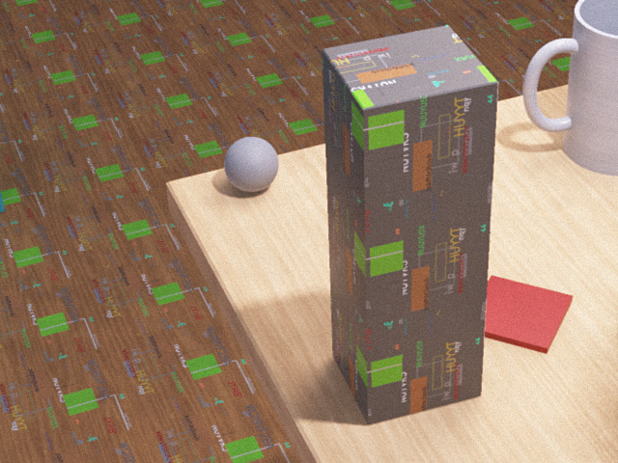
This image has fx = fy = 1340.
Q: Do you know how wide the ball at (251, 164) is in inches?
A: 1.5 inches.
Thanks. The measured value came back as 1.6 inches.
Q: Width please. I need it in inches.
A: 1.6 inches.
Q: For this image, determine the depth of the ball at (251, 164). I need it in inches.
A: 39.5 inches.
